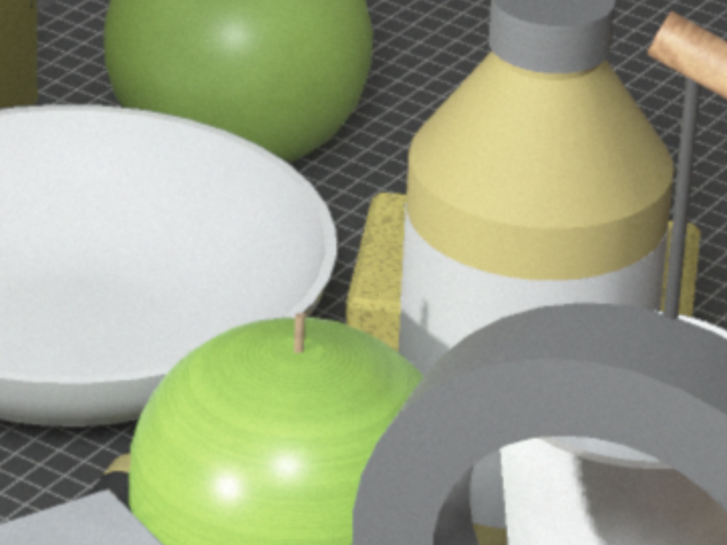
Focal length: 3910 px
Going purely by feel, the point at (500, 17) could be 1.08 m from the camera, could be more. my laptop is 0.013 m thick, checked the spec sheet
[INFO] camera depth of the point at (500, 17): 0.943 m.
